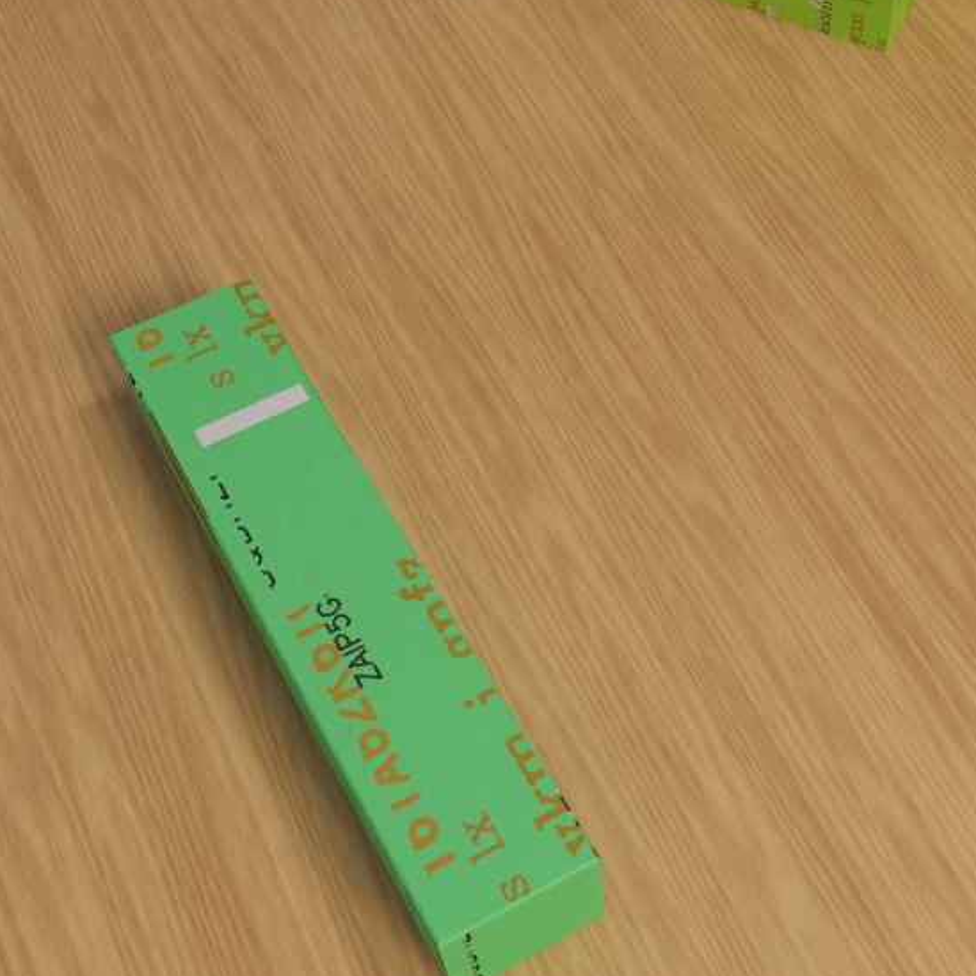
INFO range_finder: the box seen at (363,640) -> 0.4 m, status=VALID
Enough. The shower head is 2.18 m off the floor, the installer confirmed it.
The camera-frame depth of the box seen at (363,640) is 0.4 m.
